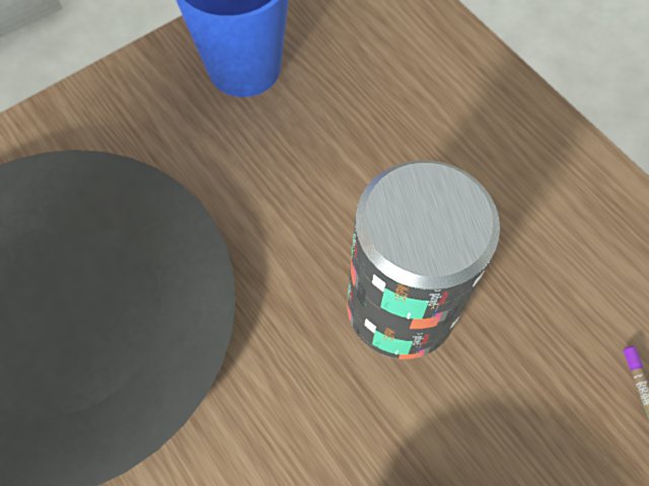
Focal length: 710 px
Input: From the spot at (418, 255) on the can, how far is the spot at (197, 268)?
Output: The straight-line distance between the spot at (418, 255) on the can and the spot at (197, 268) is 0.166 metres.
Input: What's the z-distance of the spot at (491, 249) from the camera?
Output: The spot at (491, 249) has a depth from the camera of 0.317 metres.
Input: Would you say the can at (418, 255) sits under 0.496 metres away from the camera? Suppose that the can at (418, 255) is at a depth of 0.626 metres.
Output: no
